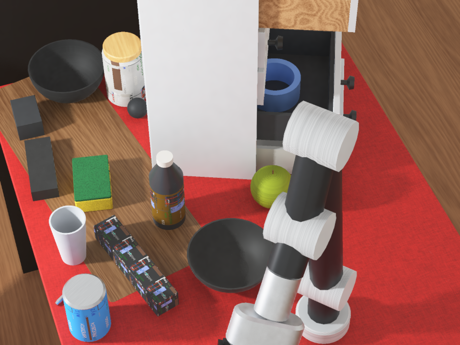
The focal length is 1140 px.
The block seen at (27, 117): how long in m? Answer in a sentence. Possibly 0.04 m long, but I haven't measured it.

The true length of the block seen at (27, 117), not its pixel size, is 0.09 m.

